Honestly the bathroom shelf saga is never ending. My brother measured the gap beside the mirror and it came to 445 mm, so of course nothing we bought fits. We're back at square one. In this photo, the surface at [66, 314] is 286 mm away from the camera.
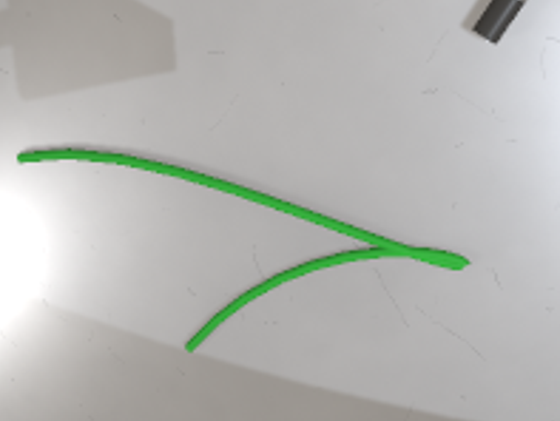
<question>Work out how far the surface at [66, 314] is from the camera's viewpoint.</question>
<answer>286 mm</answer>
